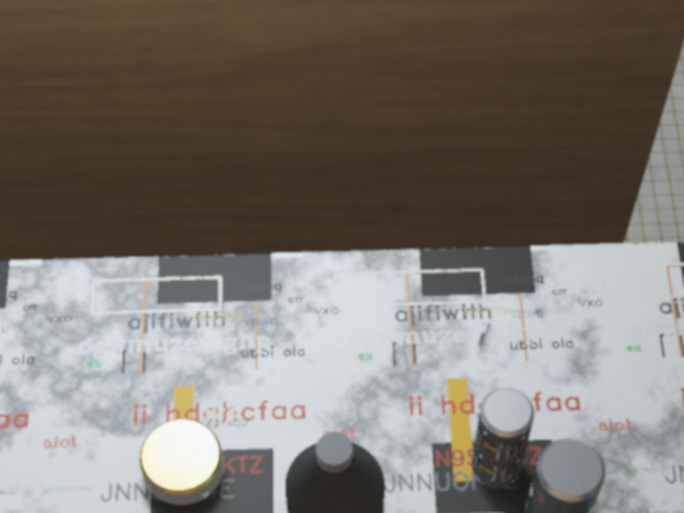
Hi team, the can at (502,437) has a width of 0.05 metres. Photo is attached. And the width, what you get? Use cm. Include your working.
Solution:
Physical span ≈ 5.0 cm (from the question)
There's nothing to calculate: the width is 5.0 cm.
